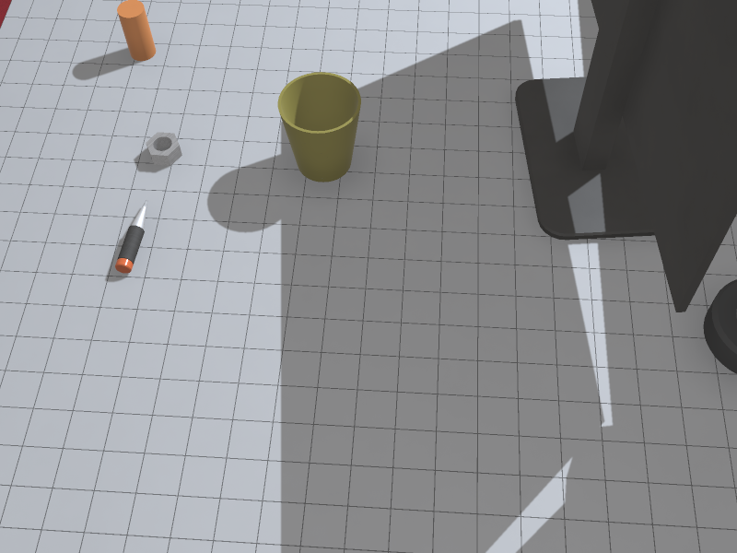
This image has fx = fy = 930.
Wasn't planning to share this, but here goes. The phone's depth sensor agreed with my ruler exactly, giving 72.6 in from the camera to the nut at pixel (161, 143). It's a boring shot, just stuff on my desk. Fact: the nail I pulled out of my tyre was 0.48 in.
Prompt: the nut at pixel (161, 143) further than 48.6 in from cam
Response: Yes.

